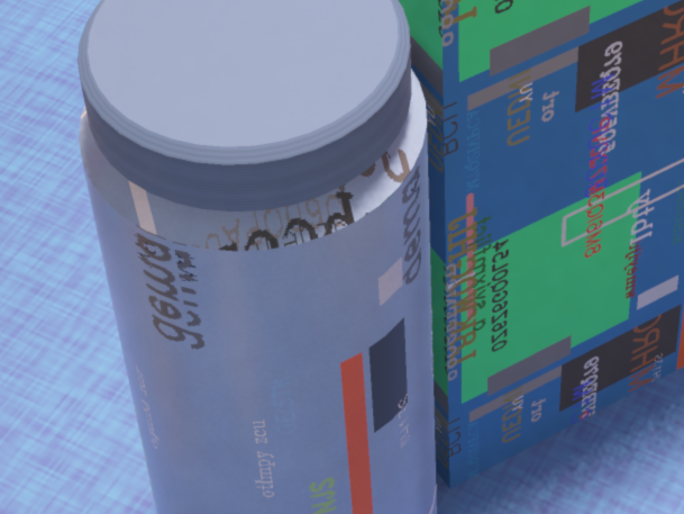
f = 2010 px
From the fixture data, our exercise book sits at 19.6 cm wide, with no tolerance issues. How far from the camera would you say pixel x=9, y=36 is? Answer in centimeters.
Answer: Its depth is about 56.7cm.
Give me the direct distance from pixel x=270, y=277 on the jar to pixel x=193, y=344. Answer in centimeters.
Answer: Somewhere around 2.5cm.
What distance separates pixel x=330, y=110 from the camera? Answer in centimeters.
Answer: Its depth is about 32.4cm.
